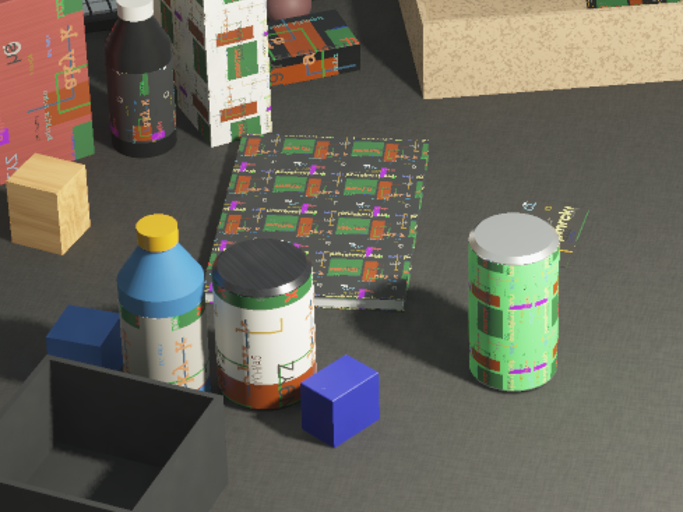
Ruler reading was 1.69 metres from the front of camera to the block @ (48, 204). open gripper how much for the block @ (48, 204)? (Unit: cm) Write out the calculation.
Distance from the camera ≈ 169.0 cm, as given
Edges: (9, 207), (87, 201)
Apparent span = √((87 - 9)² + (207 - 201)²) = 78 px
Focal length ≈ 2900 px
Actual span = distance from the camera · apparent span / focal length = 169.0 · 78 / 2900 = 4.5 cm
